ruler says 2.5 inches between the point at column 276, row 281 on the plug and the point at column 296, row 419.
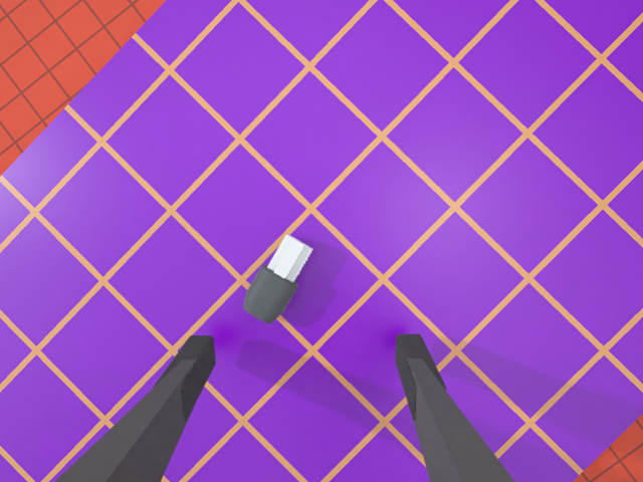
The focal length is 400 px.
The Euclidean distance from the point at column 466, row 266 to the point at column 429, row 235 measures 0.8 inches.
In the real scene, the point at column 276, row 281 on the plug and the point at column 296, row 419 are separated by 2.5 inches, point to point.
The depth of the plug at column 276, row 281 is 6.3 inches.
